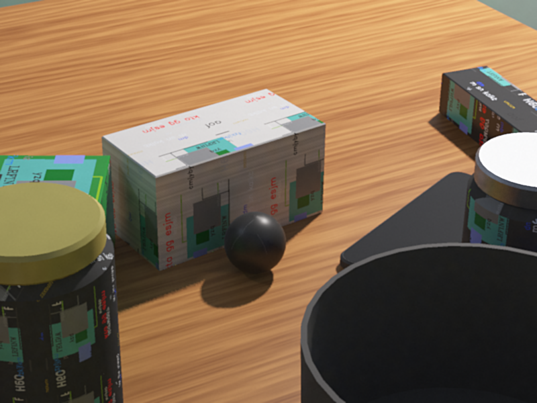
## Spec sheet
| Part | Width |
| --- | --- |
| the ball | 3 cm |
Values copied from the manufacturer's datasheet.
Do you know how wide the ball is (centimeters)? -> The stated value is 3 cm.
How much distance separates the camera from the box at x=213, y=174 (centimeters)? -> Depth: 60.6 cm.
